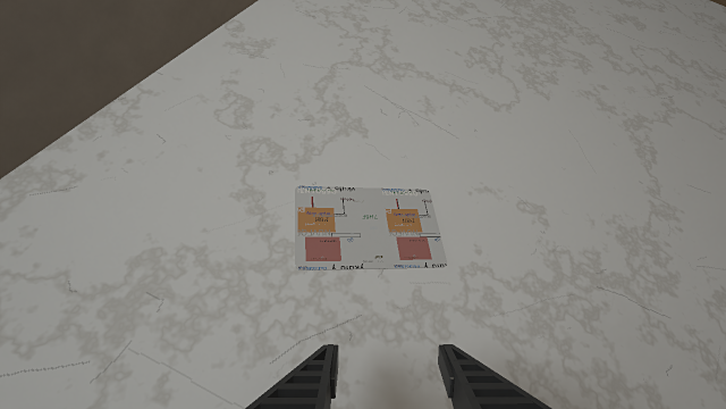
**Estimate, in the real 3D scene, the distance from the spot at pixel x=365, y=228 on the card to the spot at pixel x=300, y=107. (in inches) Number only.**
4.1

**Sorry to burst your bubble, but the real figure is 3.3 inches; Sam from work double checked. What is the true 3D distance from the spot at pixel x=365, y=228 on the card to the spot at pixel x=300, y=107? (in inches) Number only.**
3.3

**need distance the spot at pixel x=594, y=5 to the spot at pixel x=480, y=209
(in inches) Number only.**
12.6

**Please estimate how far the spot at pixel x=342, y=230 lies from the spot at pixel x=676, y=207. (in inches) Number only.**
8.1

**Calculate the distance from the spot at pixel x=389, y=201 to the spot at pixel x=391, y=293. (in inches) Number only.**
1.8

